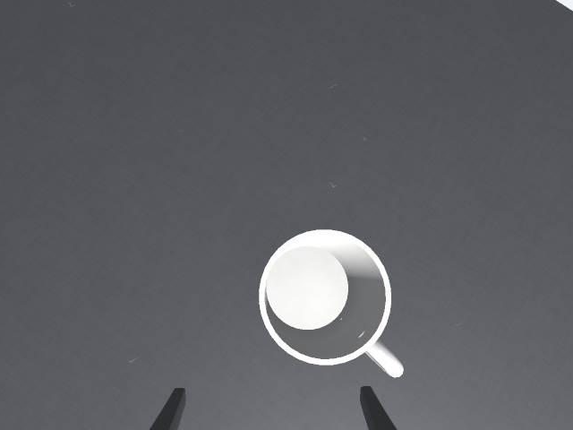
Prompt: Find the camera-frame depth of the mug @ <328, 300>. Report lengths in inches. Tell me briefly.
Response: Maybe 11.9 inches.

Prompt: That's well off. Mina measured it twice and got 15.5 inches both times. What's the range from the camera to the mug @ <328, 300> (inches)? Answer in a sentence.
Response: You said it's 15.5 inches.

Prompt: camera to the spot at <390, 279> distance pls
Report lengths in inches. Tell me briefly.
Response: 15.9 inches from the camera.

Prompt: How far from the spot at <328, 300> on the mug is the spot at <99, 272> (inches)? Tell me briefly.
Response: Straight line: 9.3 inches.

